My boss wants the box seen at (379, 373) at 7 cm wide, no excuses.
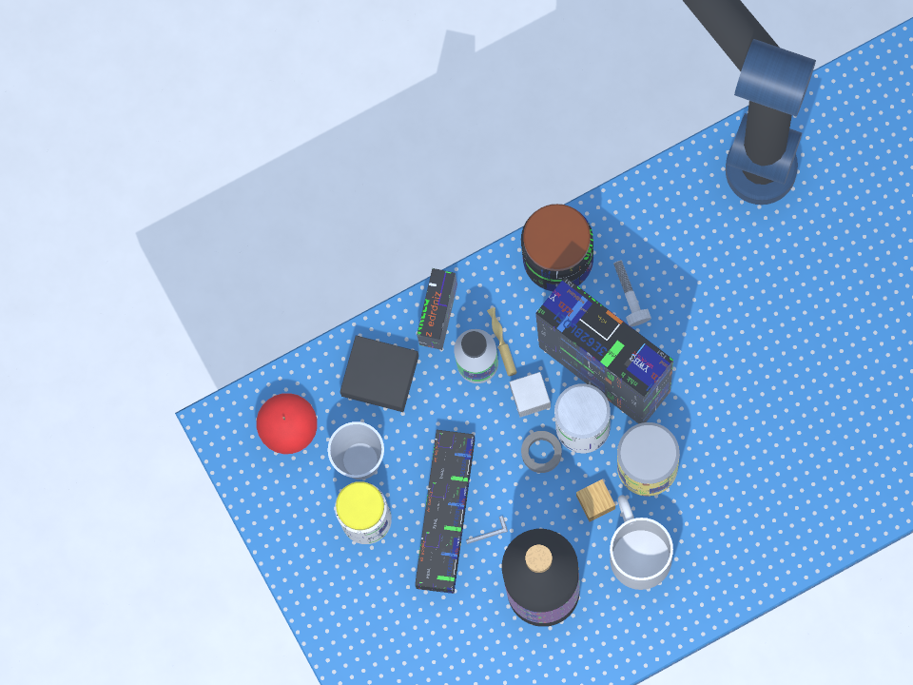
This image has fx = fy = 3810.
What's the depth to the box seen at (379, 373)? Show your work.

Physical span ~ 8.0 cm
Endpoints: (347, 365), (411, 382)
Span in the image = sqrt((411 - 347)**2 + (382 - 365)**2) = 66 px
Depth = focal length * physical span / span in the image = 3810 * 8.0 / 66 = 461.8 cm
